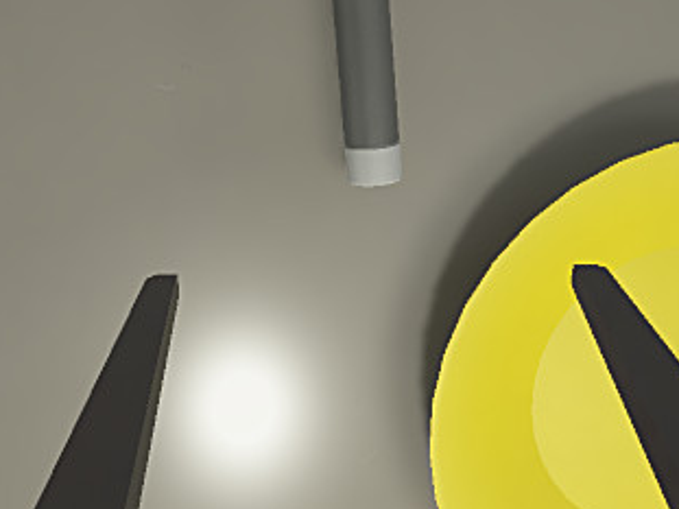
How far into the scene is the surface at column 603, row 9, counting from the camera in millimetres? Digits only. 272
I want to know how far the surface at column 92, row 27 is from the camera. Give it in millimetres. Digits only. 250
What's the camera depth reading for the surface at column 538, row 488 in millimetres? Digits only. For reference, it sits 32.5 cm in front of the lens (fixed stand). 325
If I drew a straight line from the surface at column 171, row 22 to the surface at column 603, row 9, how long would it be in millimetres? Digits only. 148
